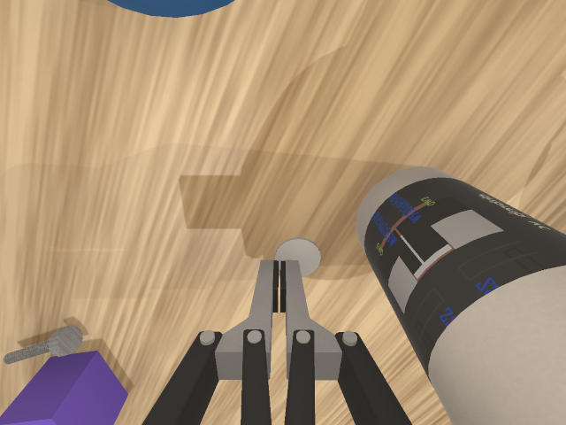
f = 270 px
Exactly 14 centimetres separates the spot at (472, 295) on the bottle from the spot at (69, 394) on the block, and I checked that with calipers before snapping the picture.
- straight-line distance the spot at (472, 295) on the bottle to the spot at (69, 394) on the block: 14 centimetres.
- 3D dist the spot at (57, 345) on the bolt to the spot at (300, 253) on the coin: 10.1 centimetres.
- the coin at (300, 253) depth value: 9.7 centimetres.
